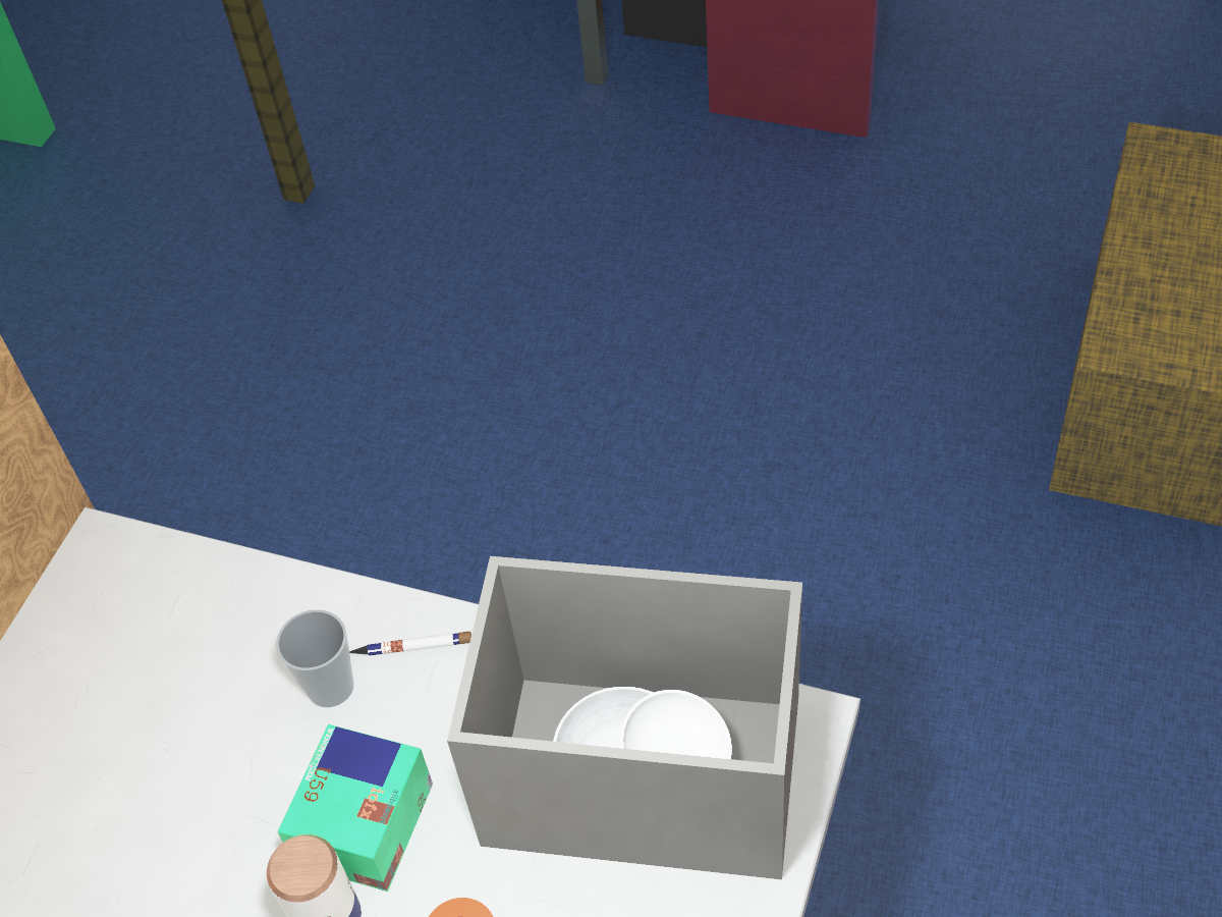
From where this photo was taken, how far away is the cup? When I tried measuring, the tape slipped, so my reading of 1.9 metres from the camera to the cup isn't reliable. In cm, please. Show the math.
Actual size: about 10.3 cm
Edge pixels: (294, 617), (350, 694)
Size in the image = sqrt((350 - 294)^2 + (694 - 617)^2) = 95 px
Focal length: about 1650 px
Distance = focal length * actual size / size in the image = 1650 * 10.3 / 95 = 178.9 cm
